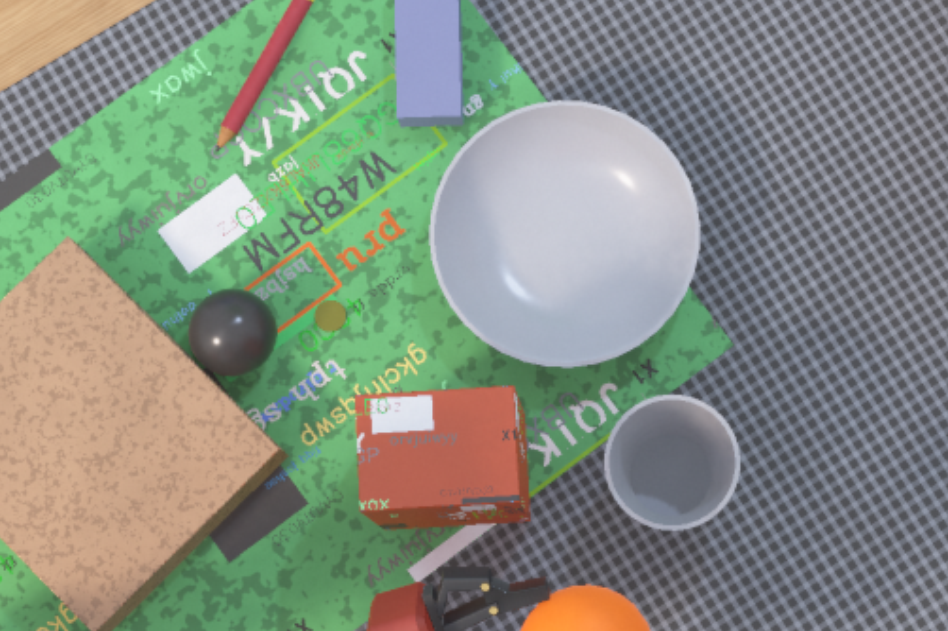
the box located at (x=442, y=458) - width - 0.1 meters
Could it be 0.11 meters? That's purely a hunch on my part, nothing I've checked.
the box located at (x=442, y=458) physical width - 0.1 meters
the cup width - 0.08 meters
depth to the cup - 1.78 meters
